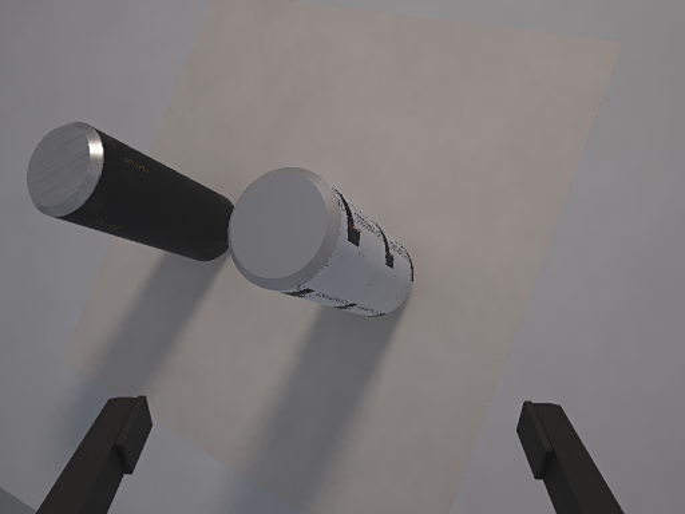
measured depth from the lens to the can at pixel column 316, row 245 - 197 mm
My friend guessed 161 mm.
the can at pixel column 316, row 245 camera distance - 197 mm
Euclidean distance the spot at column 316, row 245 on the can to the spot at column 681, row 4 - 270 mm
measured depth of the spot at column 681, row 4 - 291 mm
